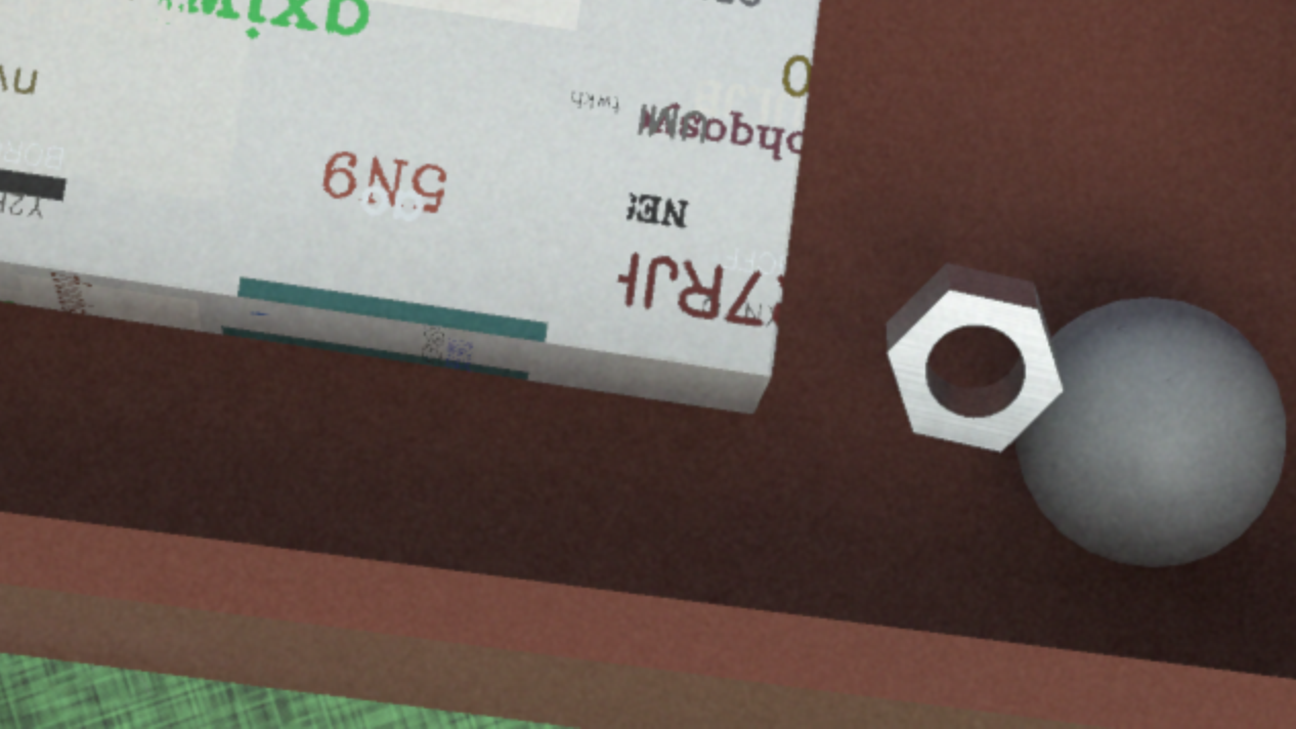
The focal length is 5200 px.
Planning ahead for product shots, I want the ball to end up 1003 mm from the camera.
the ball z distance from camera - 1073 mm.
